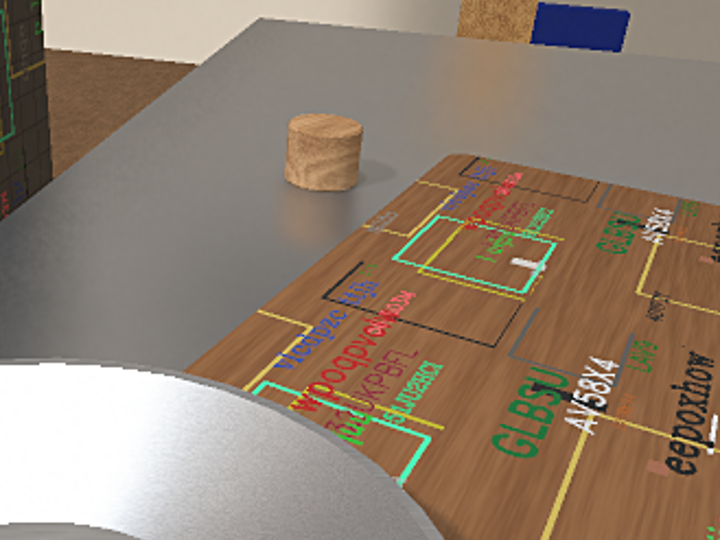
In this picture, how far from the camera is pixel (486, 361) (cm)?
It's about 28.3 cm away.
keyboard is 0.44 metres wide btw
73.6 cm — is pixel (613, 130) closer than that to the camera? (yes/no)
yes
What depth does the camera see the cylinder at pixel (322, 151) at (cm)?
Somewhere near 40.1 cm.
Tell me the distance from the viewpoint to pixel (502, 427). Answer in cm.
The camera is 25 cm from pixel (502, 427).
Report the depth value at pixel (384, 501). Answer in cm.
I'd estimate 17.8 cm.
